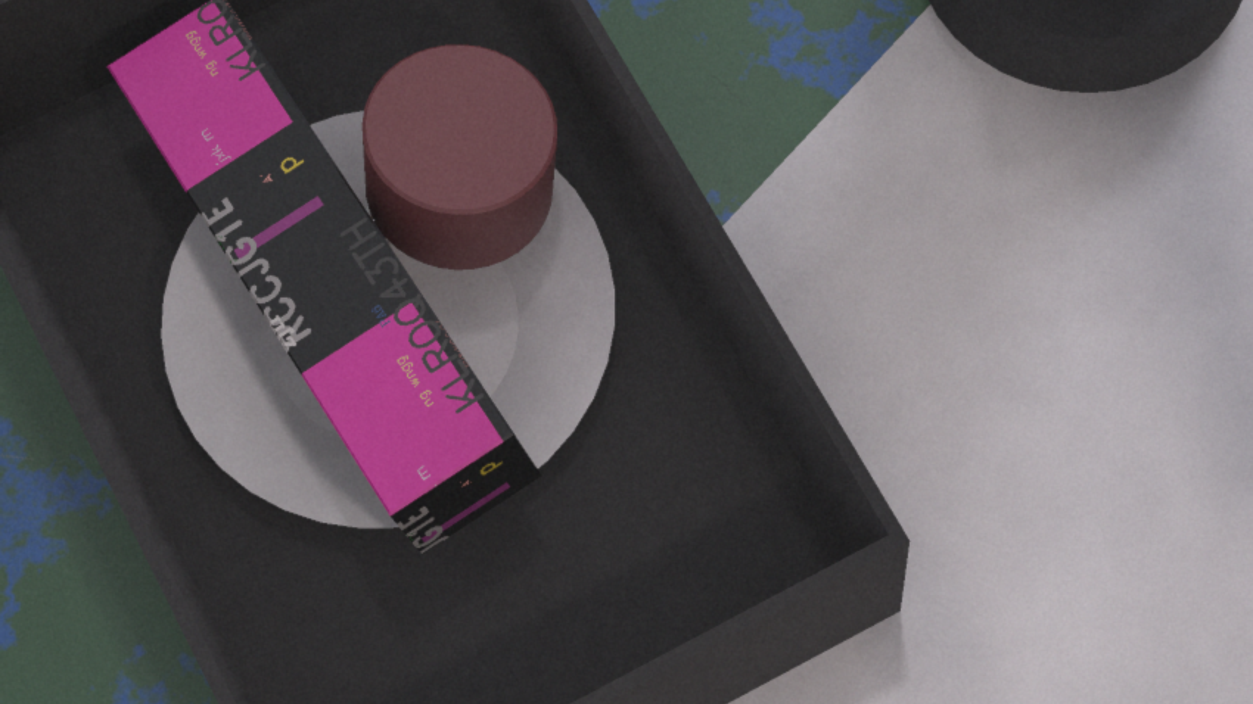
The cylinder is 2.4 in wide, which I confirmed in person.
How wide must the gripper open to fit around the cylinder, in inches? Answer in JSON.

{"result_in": 2.4}

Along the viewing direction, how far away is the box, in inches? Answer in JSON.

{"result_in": 33.6}

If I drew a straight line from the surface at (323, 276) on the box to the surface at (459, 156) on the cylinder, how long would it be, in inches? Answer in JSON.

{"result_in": 2.3}

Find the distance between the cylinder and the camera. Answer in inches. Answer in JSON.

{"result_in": 33.9}

